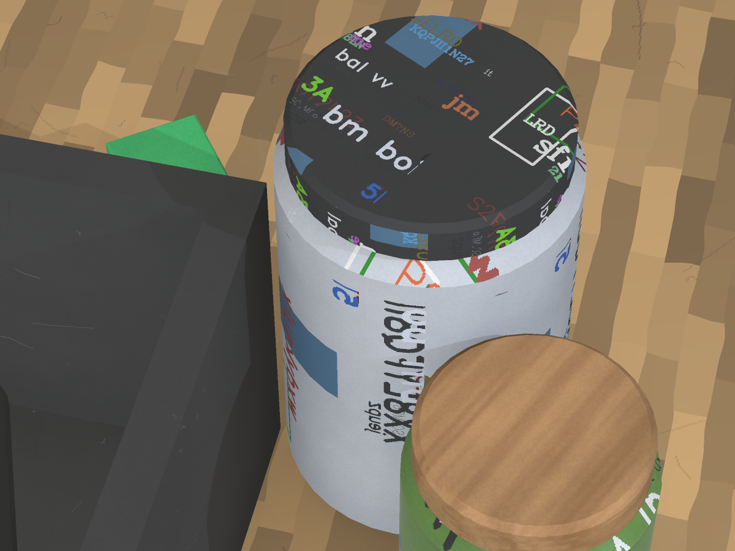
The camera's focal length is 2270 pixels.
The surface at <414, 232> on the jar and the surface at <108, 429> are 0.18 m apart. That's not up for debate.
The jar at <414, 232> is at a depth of 0.596 m.
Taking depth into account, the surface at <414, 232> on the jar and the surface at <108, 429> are 0.18 m apart.
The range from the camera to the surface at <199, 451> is 0.621 m.
